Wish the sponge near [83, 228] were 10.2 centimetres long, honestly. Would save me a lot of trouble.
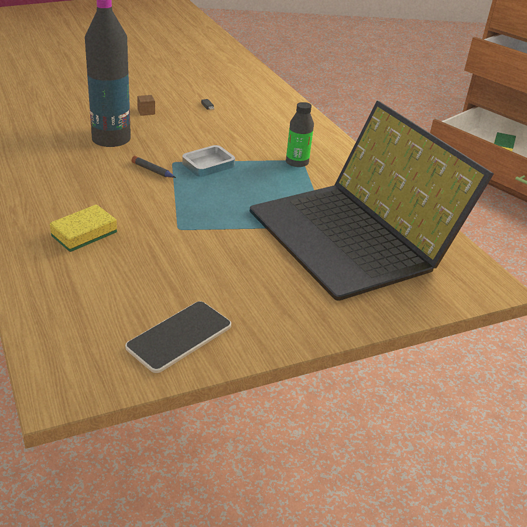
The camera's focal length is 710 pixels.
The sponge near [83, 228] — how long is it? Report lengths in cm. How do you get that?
Distance from the camera ≈ 128.9 cm
Edges: (55, 239), (111, 216)
Size in pixels = sqrt((111 - 55)^2 + (239 - 216)^2) = 61 px
Real size = distance from the camera * size in pixels / focal length = 128.9 * 61 / 710 = 11.1 cm
